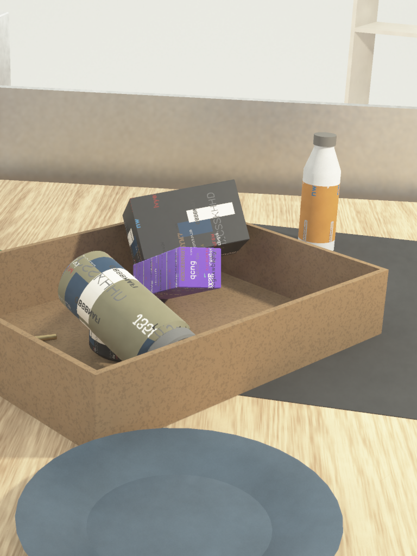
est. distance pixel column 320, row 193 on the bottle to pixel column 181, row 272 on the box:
40.4 centimeters
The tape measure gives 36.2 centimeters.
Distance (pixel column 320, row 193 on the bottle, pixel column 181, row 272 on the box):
36.2 centimeters
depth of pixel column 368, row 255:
120.4 centimeters
